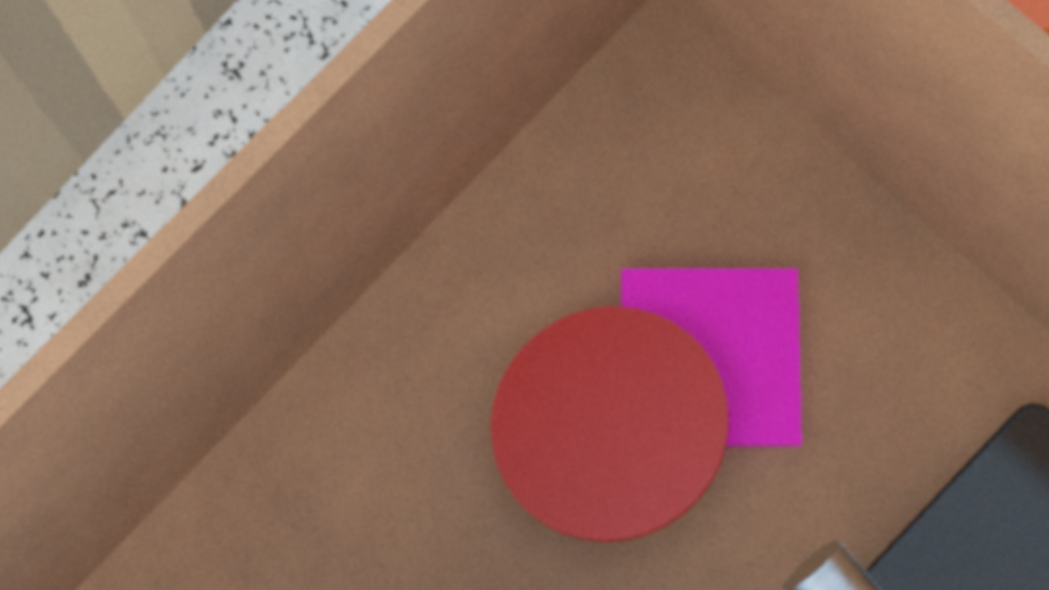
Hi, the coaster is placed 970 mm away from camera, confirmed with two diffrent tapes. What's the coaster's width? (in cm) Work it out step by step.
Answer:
Distance from the camera ≈ 97.0 cm (given)
Endpoints: (525, 508), (694, 338)
Apparent size = √((694 - 525)² + (508 - 338)²) = 240 px
Focal length ≈ 2280 px
Real size = distance from the camera × apparent size / focal length = 97.0 × 240 / 2280 = 10.2 cm
